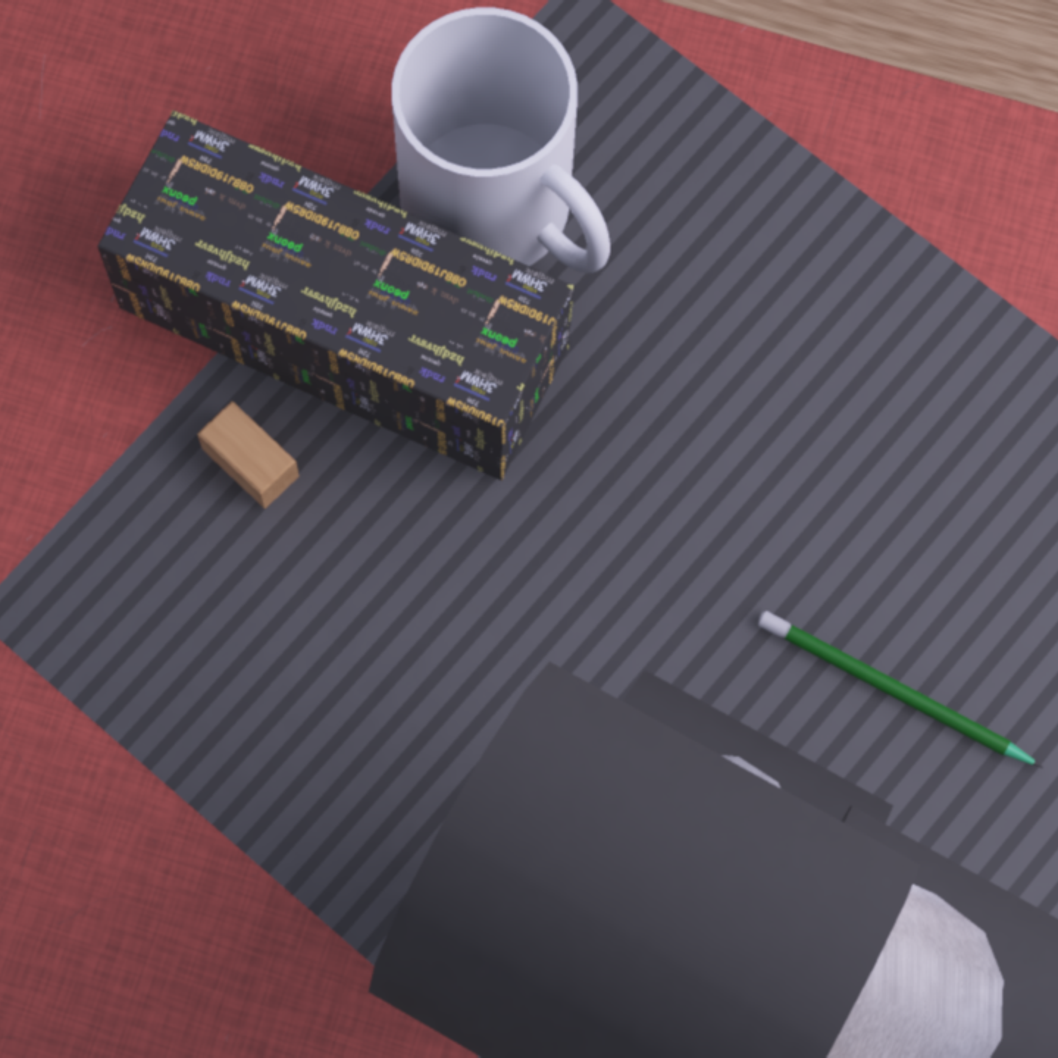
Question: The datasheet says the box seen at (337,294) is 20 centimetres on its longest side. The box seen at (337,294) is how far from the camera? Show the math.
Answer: Actual size ≈ 20.0 cm (as stated)
Opposite edges: (126, 197), (547, 387)
Size in the image = √((547 − 126)² + (387 − 197)²) = 462 px
Focal length ≈ 2660 px
Distance from the camera = focal length × actual size / size in the image = 2660 × 20.0 / 462 = 115.2 cm
